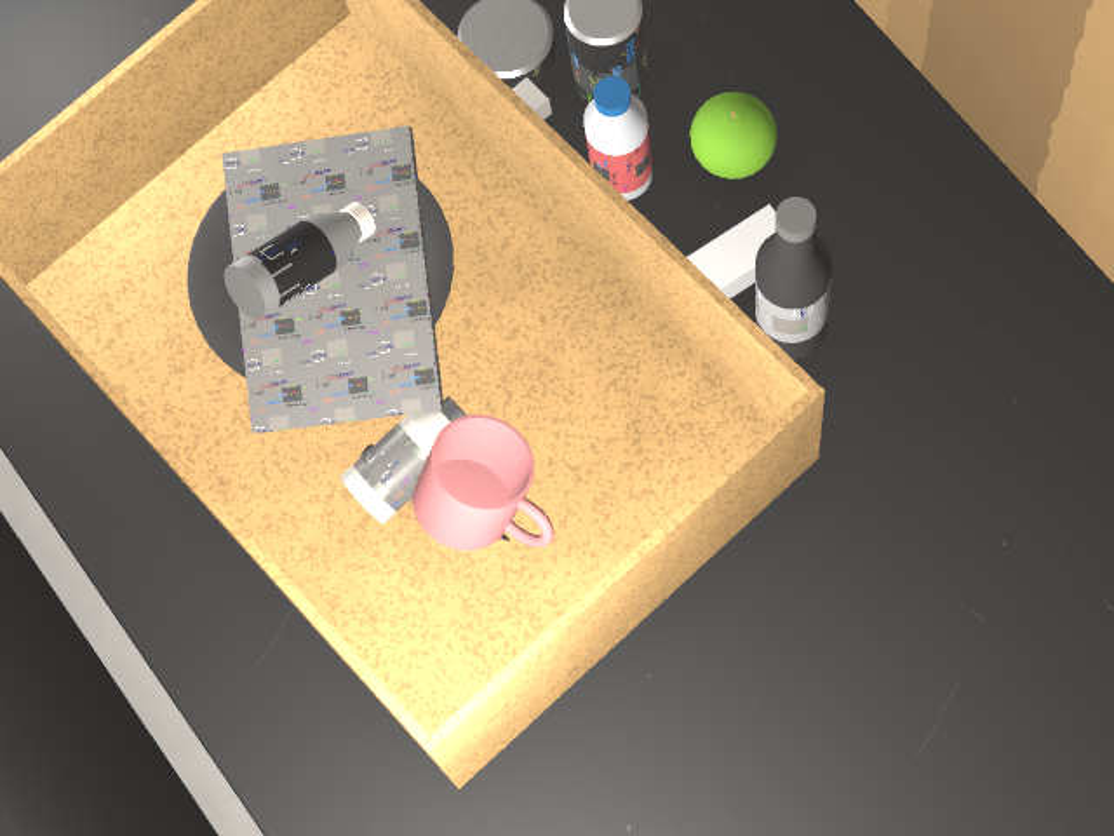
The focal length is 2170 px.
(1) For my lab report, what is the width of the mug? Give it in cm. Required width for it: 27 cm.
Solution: My estimate is 9 cm.
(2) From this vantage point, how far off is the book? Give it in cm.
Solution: Roughly 177 cm.
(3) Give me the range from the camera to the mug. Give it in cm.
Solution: It's 176 cm away.
